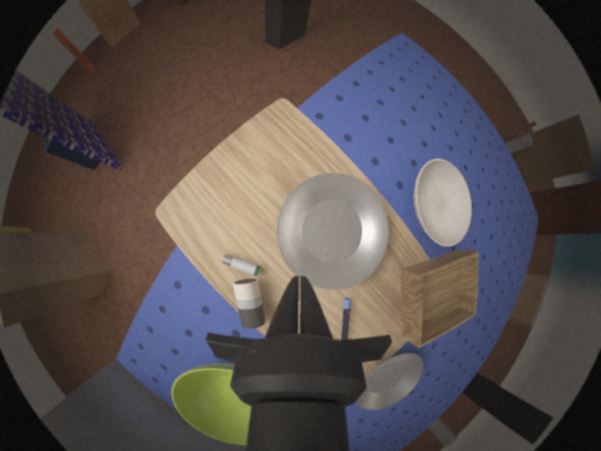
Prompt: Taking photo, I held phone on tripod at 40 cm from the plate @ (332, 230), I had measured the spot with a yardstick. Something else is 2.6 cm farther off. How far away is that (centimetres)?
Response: 42.6 cm

